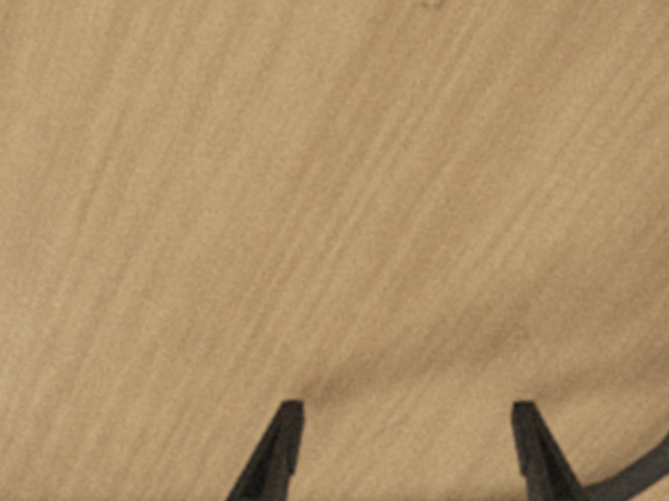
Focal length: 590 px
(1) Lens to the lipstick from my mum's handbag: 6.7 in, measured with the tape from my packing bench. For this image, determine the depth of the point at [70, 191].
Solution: 4.7 in
